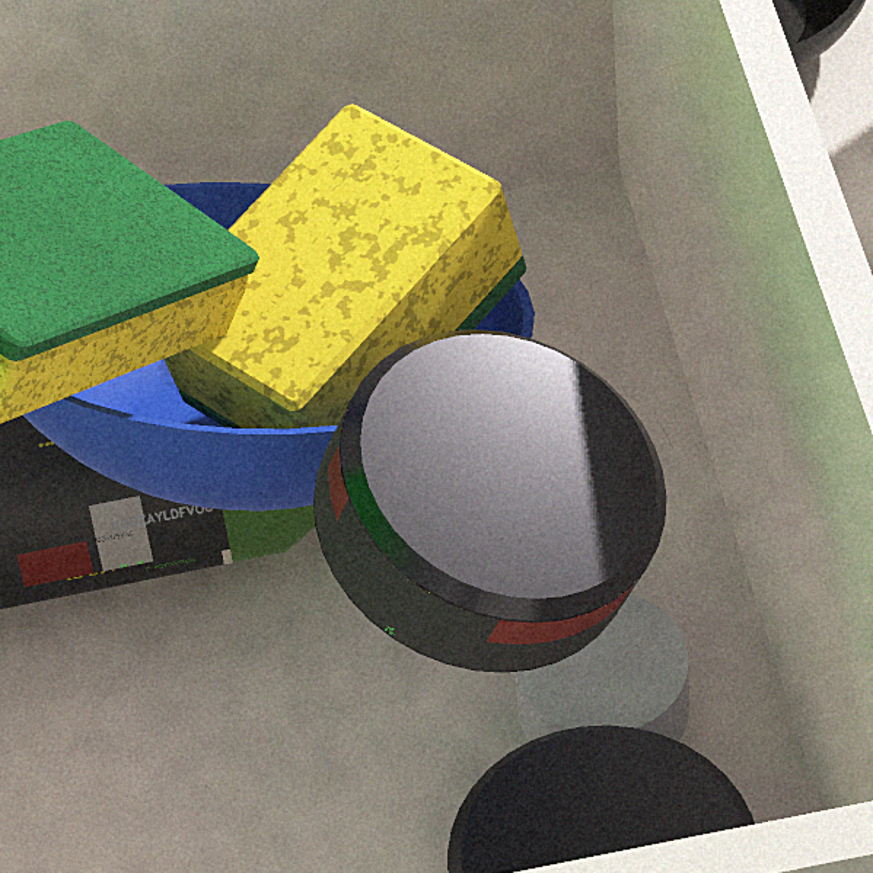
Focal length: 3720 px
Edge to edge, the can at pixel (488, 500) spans 0.083 metres.
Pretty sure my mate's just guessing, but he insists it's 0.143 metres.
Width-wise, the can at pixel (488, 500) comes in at 0.083 metres.
